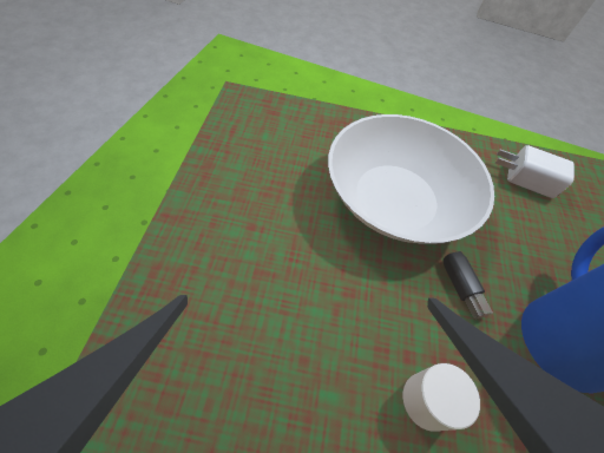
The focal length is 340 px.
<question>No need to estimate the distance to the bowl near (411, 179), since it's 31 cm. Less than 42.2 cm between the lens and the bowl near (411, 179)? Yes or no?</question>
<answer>yes</answer>
